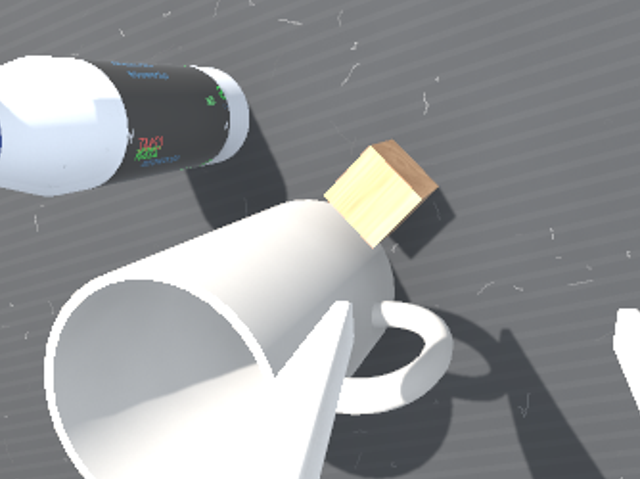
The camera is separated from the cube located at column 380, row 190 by 0.207 m.
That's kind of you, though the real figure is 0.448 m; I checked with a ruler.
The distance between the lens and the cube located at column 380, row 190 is 0.448 m.
